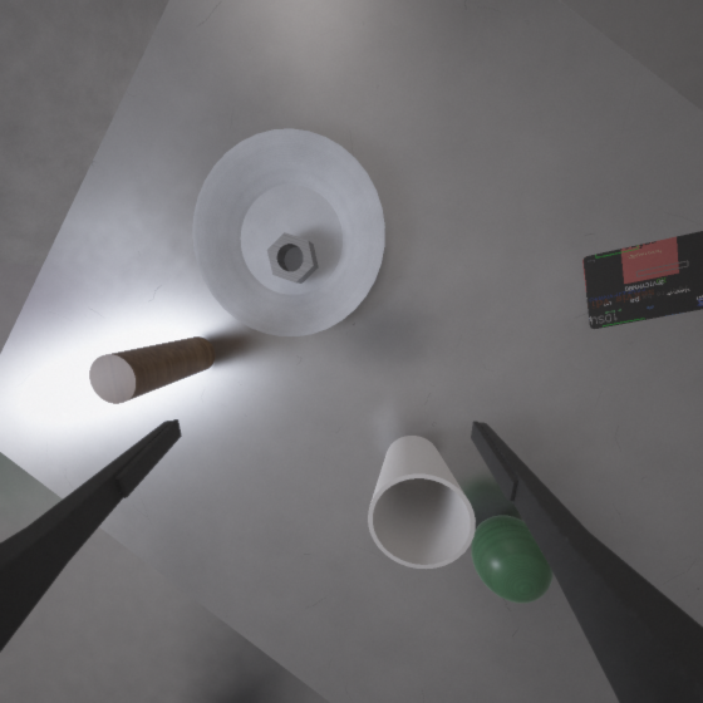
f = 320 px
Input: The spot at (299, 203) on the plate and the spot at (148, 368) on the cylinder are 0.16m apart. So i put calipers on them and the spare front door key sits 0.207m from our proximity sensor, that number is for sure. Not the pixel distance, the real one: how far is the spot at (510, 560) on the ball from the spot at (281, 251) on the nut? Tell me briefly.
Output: Straight line: 0.279m.
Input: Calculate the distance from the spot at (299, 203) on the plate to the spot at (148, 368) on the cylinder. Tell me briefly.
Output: 0.16m
